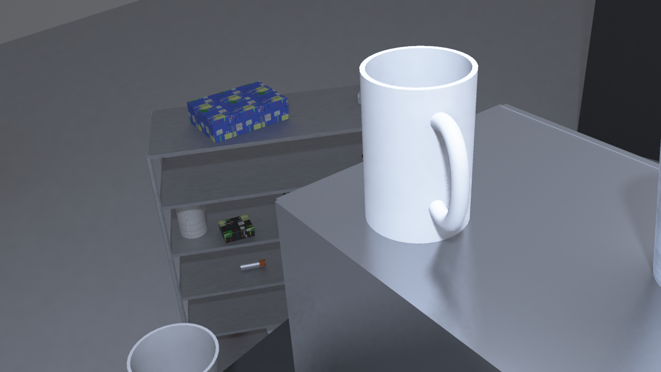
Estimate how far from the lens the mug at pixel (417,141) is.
384 millimeters
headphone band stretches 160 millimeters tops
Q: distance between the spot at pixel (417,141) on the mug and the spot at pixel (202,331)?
380 millimeters
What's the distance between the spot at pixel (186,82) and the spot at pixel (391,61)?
3660 millimeters
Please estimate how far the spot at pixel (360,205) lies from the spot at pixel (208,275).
1530 millimeters
